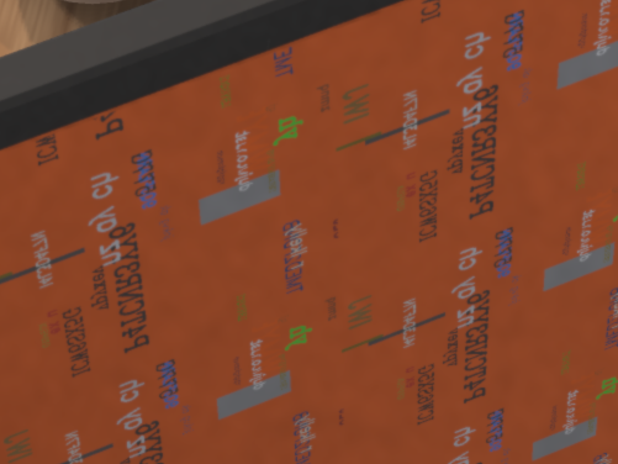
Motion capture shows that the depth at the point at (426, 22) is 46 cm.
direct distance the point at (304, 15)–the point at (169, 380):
8 cm
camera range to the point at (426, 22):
46 cm
